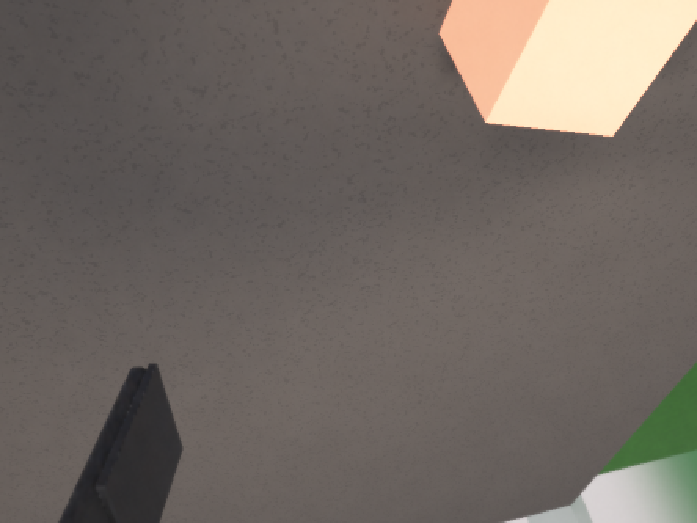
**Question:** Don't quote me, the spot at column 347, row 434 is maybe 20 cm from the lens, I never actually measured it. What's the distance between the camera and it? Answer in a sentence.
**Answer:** Its depth is about 36.2 cm.

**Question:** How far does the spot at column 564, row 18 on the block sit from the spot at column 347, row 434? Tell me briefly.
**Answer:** About 28.9 cm, straight-line.

